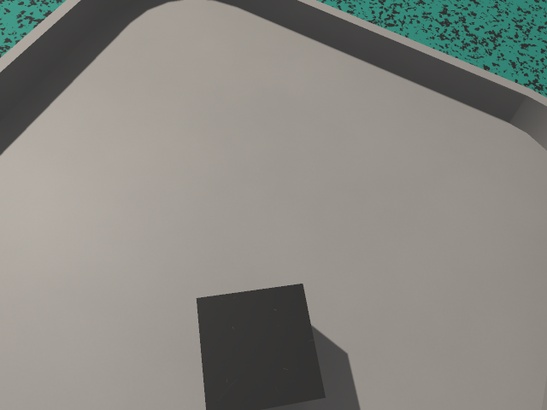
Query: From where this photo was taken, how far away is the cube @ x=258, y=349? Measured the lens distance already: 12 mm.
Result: That 12 mm doesn't fit this picture. I'd estimate 12 centimetres.
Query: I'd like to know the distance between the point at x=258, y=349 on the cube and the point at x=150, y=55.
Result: 15.6 centimetres
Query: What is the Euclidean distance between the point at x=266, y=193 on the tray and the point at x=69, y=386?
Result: 10.1 centimetres
